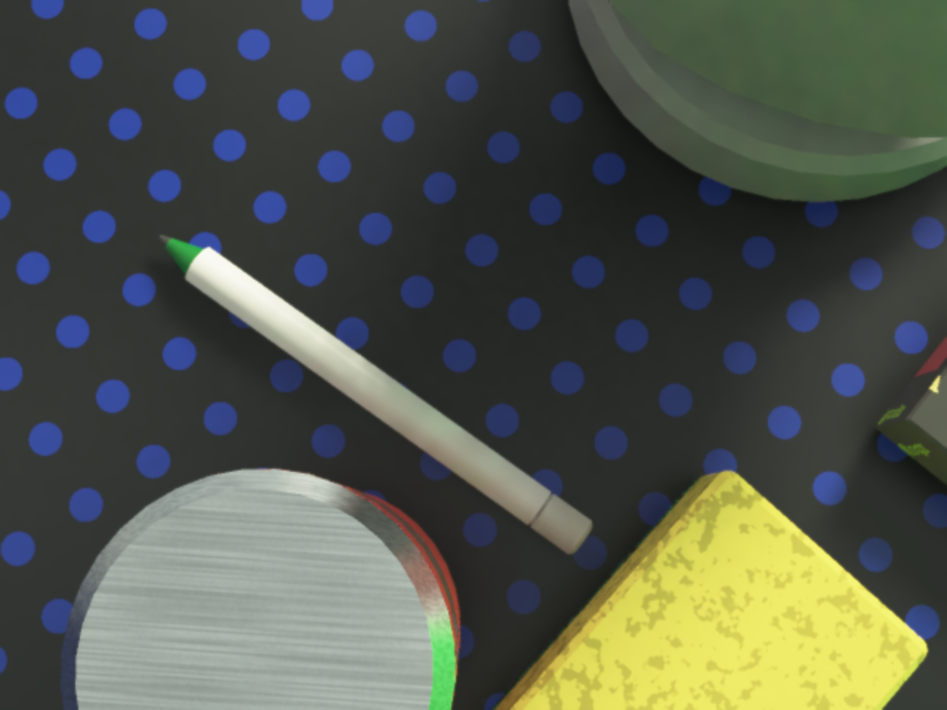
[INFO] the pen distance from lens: 343 millimetres
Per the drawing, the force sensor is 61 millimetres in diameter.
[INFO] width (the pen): 11 millimetres
